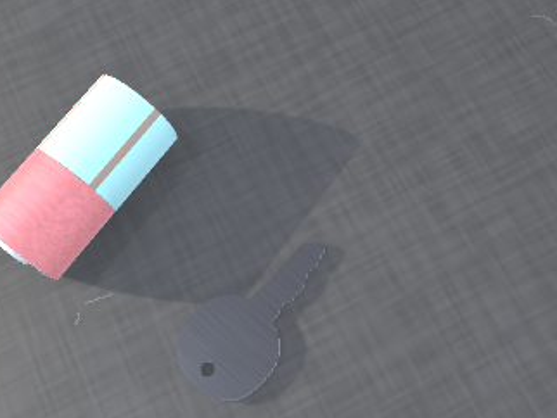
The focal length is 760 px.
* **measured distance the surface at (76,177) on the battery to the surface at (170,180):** 0.032 m
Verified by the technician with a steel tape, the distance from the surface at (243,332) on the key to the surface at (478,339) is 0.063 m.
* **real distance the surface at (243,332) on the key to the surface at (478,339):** 0.063 m
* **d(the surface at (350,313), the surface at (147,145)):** 0.071 m
